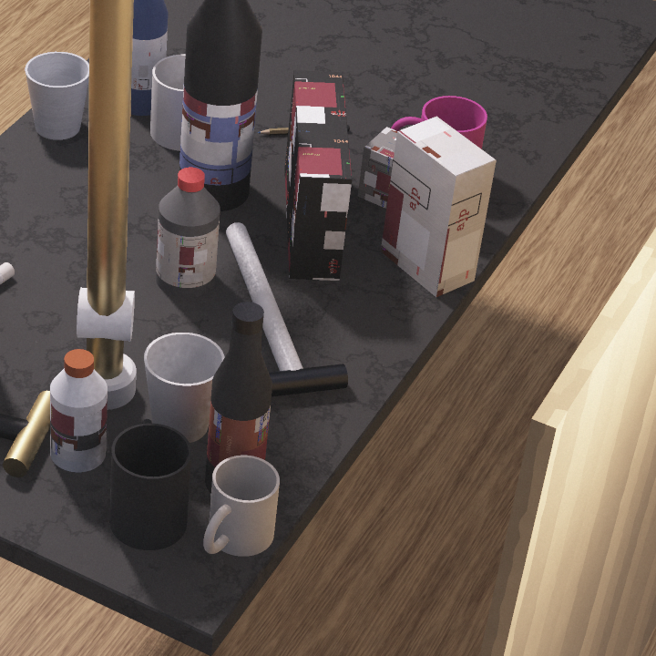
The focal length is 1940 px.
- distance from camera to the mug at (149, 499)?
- 6.2 ft.
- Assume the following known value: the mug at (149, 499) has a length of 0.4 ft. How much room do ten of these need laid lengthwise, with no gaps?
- 4 ft.
